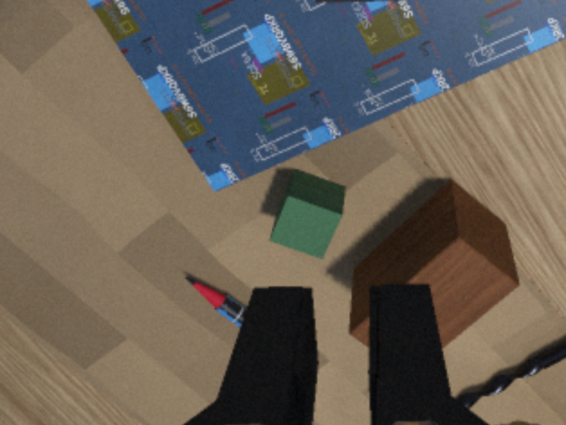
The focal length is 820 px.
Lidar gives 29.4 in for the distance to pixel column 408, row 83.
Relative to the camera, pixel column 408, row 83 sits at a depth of 29.4 in.
